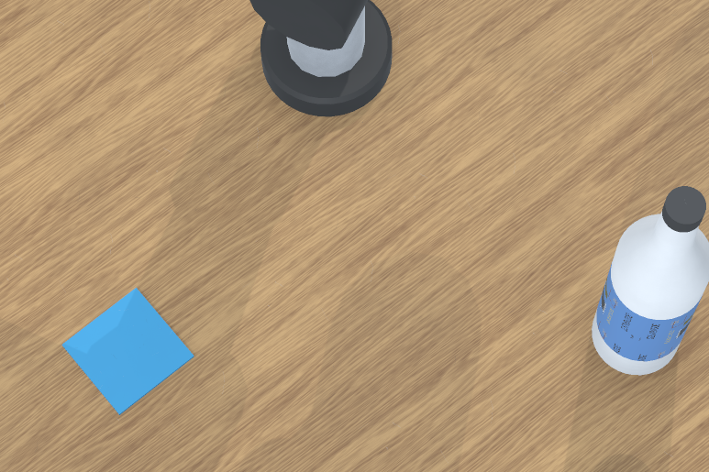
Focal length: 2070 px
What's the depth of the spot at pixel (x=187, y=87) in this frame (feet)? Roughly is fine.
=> 6 feet
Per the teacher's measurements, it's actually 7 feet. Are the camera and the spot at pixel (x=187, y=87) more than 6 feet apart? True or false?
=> true
